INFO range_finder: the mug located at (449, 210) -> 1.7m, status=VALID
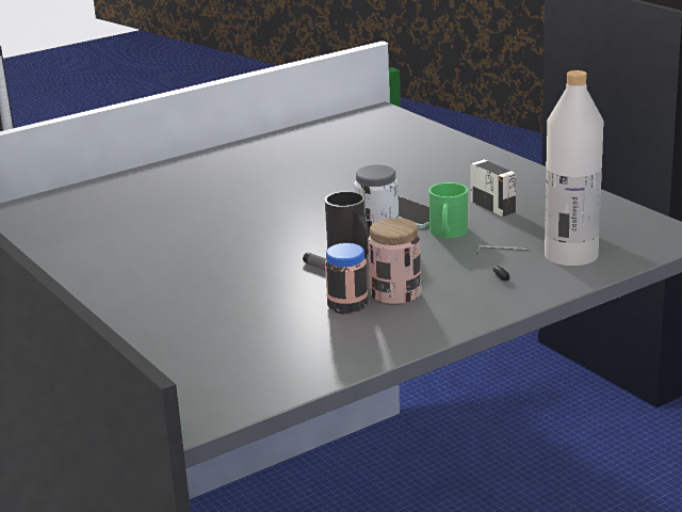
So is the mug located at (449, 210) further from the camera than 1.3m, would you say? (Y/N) Y
